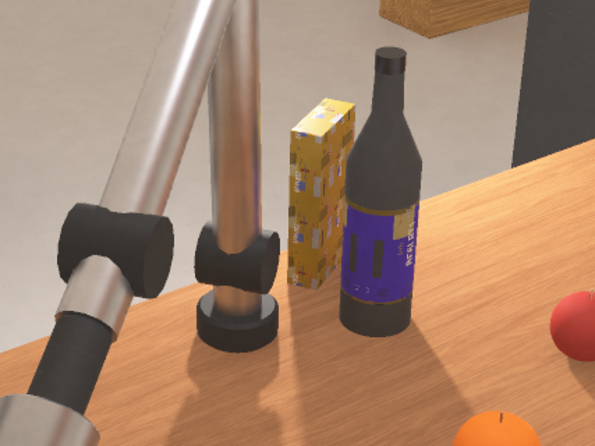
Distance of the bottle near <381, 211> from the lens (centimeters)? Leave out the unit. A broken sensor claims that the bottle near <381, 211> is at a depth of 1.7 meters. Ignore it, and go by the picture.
135.1
